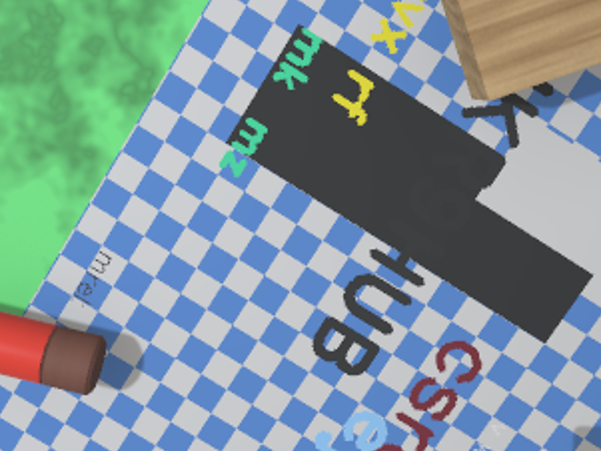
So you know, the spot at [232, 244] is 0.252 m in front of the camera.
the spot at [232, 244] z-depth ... 0.252 m
